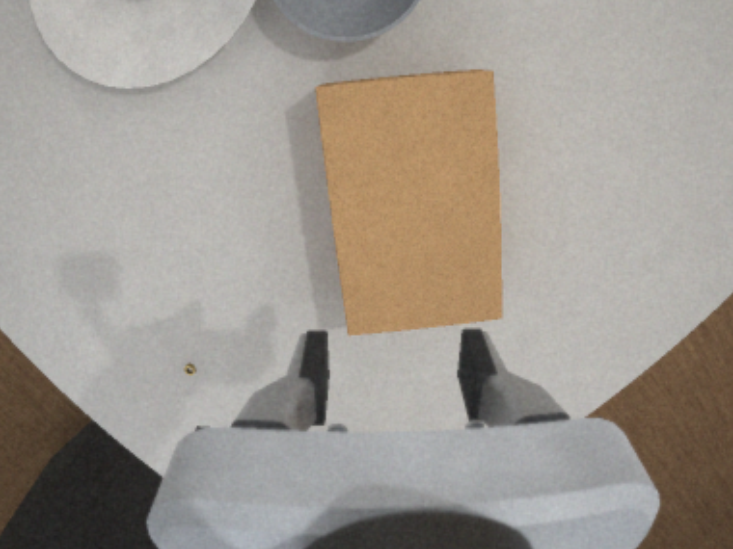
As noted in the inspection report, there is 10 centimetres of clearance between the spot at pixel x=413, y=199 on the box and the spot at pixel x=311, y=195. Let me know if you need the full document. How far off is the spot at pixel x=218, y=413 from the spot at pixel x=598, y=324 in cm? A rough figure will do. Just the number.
40
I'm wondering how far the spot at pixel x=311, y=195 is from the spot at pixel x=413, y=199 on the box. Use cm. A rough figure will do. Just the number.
10
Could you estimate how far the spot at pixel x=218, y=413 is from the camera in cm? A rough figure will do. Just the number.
52
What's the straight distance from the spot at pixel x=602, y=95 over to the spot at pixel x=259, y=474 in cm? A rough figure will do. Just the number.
41
